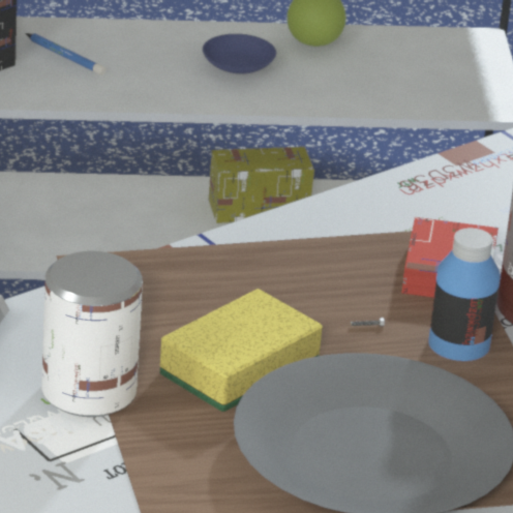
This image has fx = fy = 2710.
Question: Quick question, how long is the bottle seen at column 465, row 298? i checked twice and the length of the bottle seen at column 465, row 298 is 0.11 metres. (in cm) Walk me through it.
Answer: True size ≈ 11.0 cm (your figure)
No estimate is needed, so the answer is 11.0 cm.
